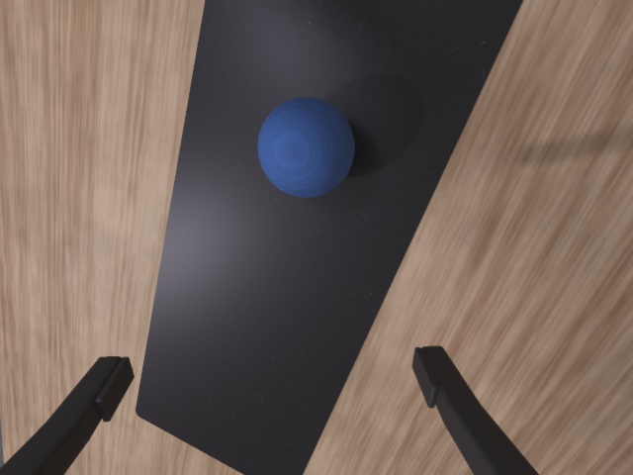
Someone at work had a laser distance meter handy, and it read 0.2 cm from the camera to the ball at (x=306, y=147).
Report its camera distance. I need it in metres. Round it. Roughly 0.2 m. The 0.2 cm figure must have the wrong number or unit.
